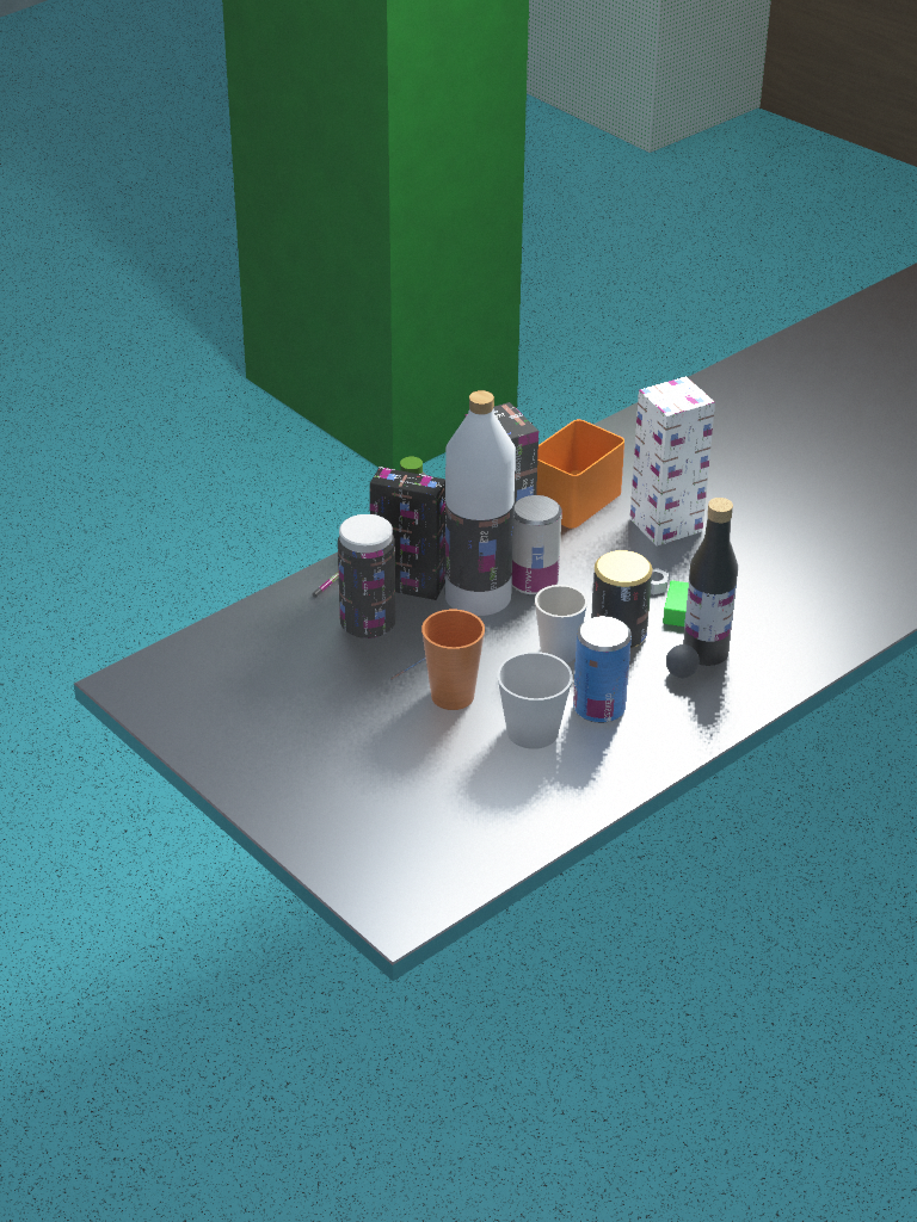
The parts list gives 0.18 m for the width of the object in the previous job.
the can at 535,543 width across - 0.06 m
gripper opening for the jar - 0.07 m
